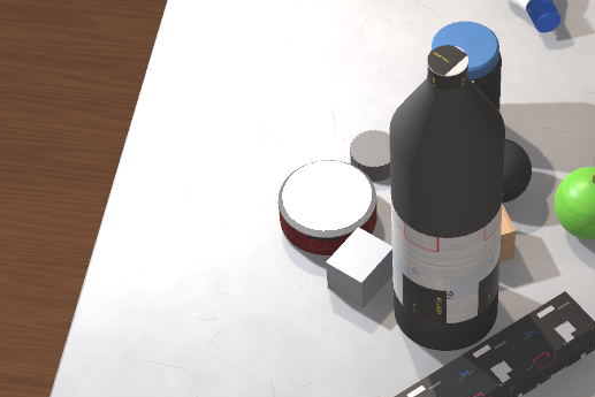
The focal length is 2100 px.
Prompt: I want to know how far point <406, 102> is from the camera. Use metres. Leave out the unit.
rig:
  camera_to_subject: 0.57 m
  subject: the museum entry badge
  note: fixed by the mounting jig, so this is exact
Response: 1.58

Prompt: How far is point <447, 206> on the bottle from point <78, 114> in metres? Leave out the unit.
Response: 1.64

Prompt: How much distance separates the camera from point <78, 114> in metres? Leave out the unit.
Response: 3.17

